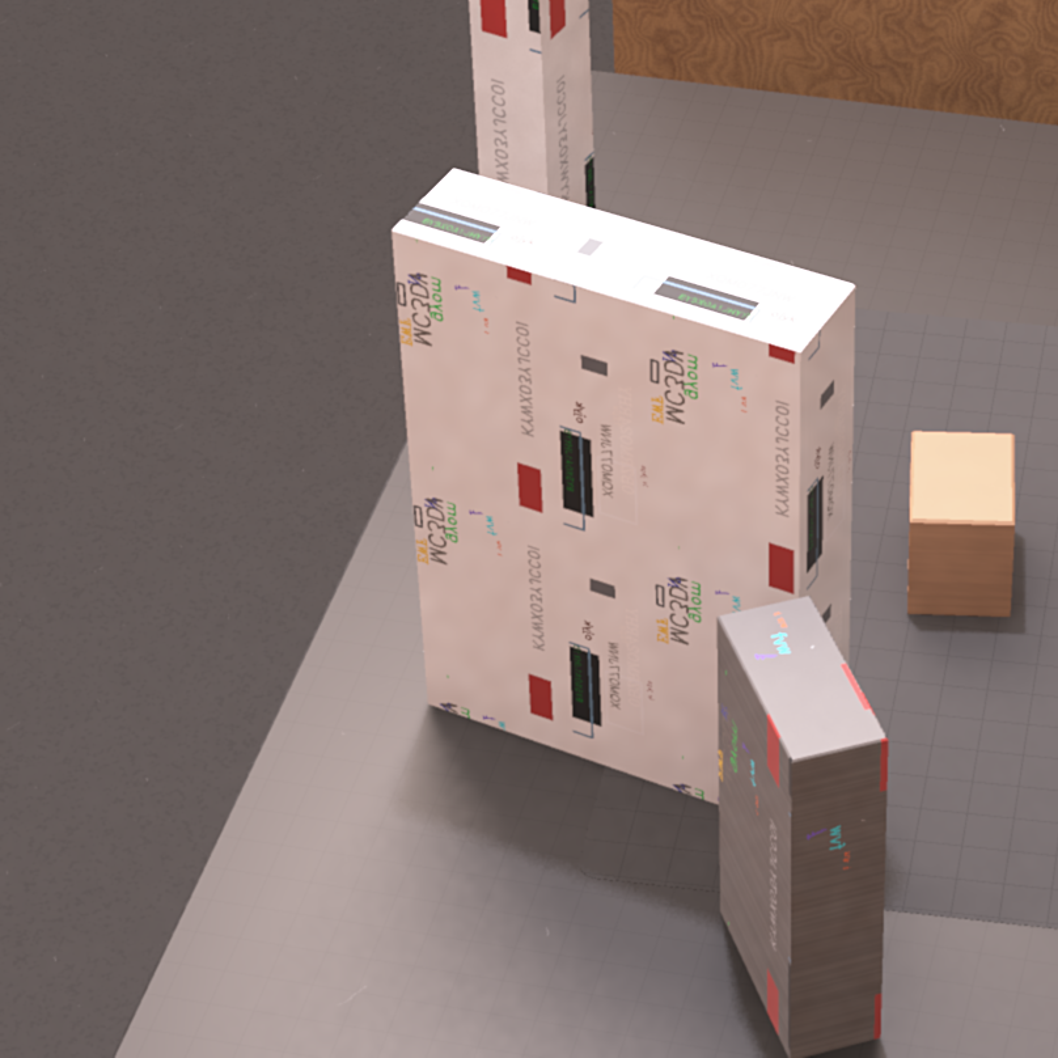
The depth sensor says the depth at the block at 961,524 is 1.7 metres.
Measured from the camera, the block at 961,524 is 1.7 metres away.
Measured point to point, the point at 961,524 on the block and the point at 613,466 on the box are 0.22 metres apart.
